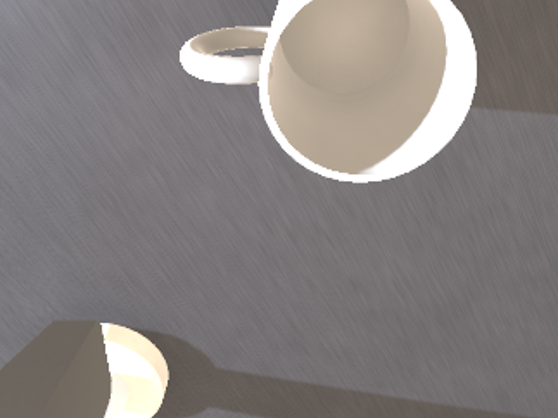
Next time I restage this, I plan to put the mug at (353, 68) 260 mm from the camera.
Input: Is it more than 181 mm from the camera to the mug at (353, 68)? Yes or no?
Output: Yes.
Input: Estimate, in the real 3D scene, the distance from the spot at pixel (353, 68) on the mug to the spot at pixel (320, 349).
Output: Between the spot at pixel (353, 68) on the mug and the spot at pixel (320, 349), the distance is 205 mm.
